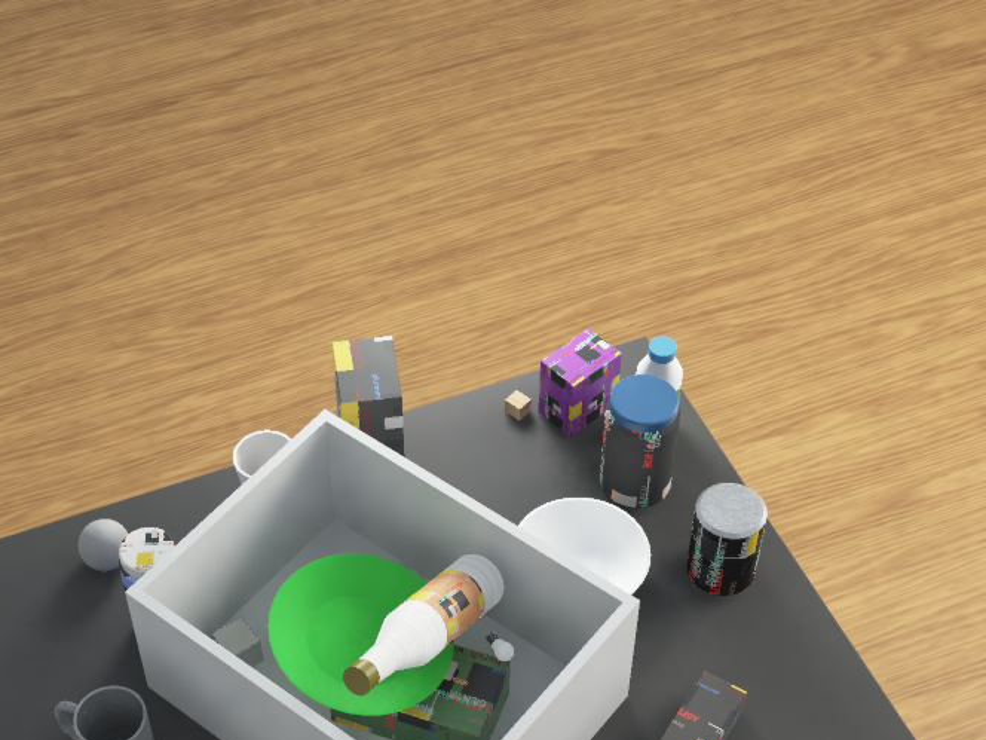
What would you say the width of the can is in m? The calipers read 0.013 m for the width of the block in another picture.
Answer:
0.07 m
